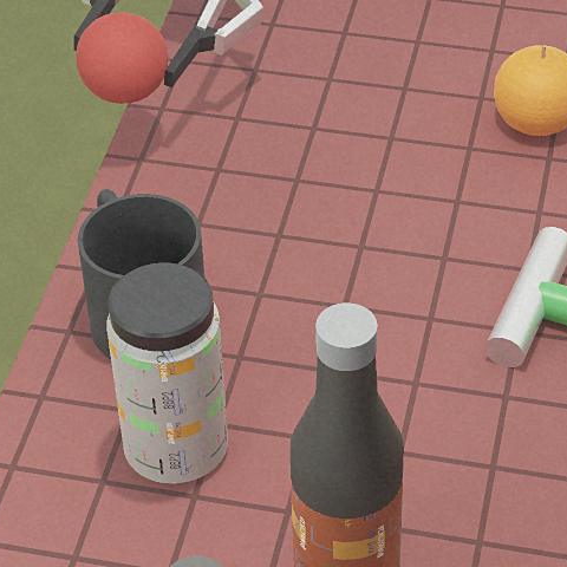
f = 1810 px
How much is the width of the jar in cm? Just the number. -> 6
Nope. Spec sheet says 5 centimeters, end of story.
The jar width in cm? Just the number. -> 5
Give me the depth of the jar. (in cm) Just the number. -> 81
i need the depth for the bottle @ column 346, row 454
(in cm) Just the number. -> 72
